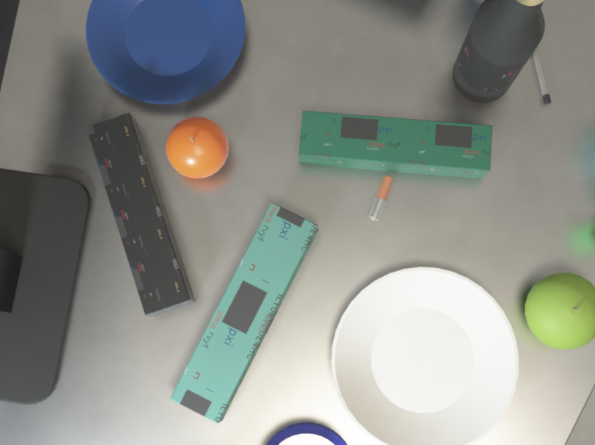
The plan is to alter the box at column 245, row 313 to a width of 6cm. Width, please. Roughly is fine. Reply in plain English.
The box at column 245, row 313 has a width of 5cm.
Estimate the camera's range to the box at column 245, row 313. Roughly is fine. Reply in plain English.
The box at column 245, row 313 is at a depth of 81cm.
